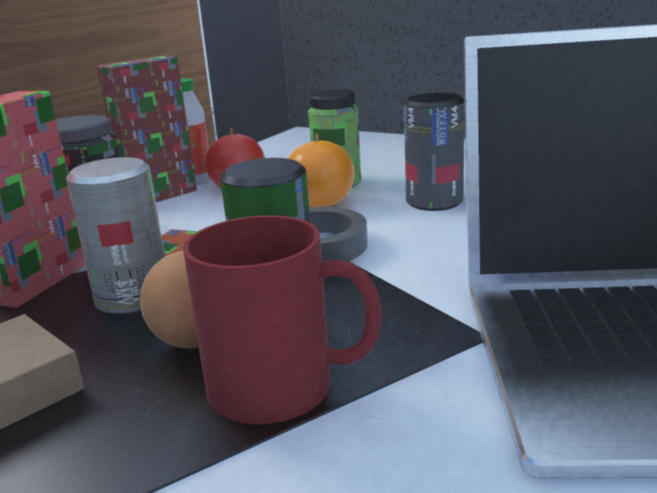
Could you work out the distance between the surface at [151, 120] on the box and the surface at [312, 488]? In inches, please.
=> Roughly 22.6 inches in a straight line.
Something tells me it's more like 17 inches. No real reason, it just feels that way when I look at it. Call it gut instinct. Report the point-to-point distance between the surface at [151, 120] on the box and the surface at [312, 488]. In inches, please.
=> Around 22.6 inches.
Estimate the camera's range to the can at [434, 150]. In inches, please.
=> It's about 28.5 inches away.
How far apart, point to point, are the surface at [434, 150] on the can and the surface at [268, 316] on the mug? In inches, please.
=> They're about 15.5 inches apart.
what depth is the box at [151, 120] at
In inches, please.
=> Maybe 32.1 inches.
